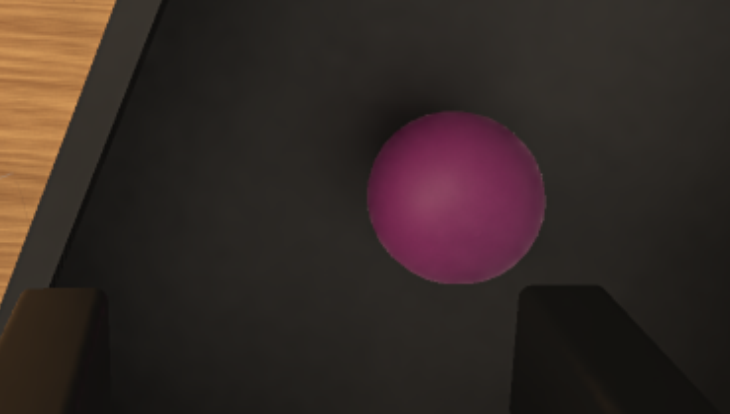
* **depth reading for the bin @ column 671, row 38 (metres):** 0.244
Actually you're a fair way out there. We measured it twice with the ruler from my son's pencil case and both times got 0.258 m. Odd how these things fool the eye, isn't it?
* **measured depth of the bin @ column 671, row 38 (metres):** 0.258
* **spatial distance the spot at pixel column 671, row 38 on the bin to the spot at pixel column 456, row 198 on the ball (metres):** 0.086
